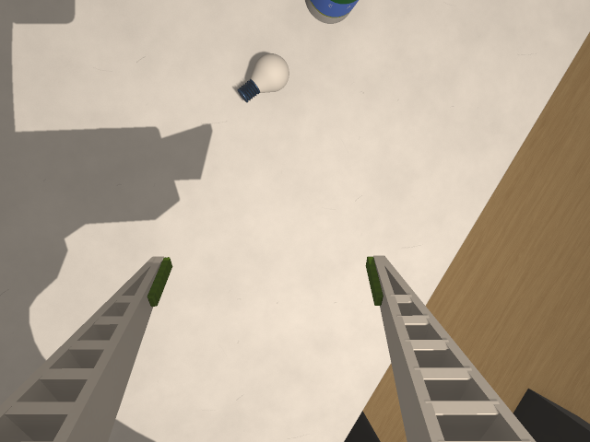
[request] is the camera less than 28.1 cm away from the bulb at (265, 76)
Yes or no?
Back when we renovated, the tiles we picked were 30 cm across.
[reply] No
